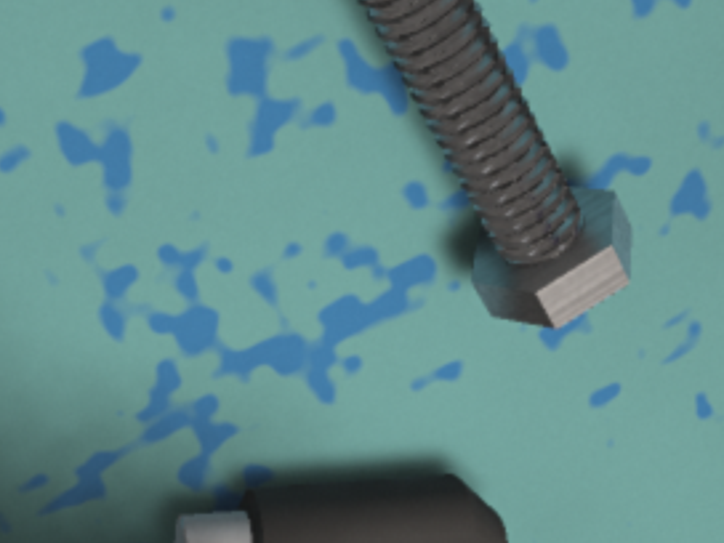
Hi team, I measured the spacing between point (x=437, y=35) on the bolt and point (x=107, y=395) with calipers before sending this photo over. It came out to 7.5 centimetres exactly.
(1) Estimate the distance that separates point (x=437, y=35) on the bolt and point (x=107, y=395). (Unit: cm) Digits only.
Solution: 7.5
